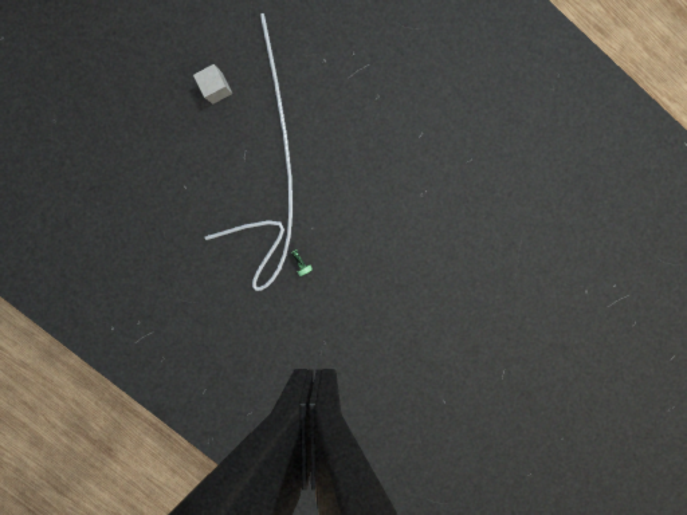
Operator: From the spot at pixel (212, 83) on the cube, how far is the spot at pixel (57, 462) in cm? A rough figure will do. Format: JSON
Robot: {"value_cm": 146}
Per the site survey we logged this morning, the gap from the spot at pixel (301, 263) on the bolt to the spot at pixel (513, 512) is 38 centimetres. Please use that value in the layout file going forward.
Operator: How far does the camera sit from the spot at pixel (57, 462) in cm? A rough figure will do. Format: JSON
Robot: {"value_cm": 126}
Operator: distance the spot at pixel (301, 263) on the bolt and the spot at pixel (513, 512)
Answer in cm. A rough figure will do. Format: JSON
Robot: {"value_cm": 38}
